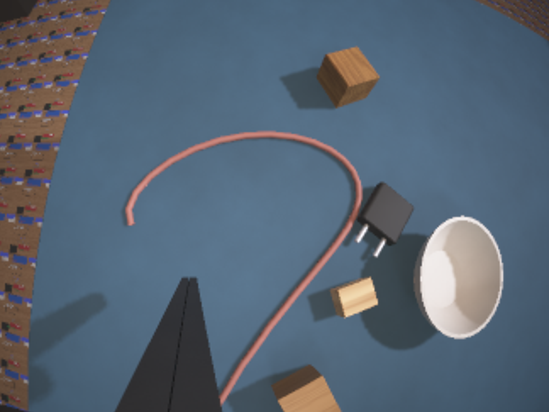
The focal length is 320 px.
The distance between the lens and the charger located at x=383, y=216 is 0.24 metres.
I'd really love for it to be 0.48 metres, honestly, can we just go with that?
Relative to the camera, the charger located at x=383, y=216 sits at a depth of 0.24 metres.
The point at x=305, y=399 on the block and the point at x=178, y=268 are 0.13 metres apart.
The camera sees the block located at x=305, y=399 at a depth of 0.18 metres.
